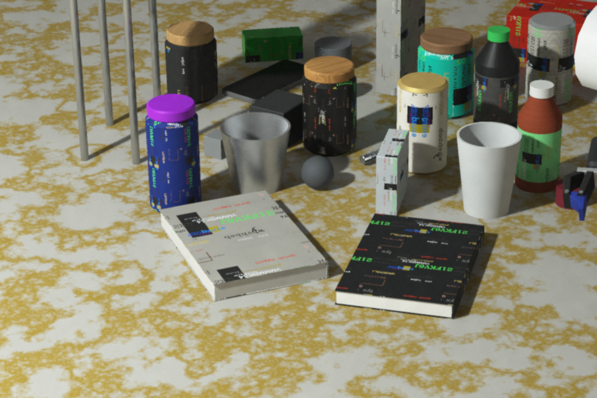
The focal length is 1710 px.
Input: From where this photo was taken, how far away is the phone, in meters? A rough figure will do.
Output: Measured from the camera, the phone is 2.5 metres away.
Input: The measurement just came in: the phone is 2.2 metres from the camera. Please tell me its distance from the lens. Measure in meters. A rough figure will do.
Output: Relative to the camera, the phone sits at a depth of 2.2 metres.
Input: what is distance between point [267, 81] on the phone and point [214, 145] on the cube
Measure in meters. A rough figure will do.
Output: The distance from point [267, 81] on the phone to point [214, 145] on the cube is 0.2 metres.
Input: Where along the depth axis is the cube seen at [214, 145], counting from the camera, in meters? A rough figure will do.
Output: Along the camera's viewing axis, the cube seen at [214, 145] is 2 metres out.
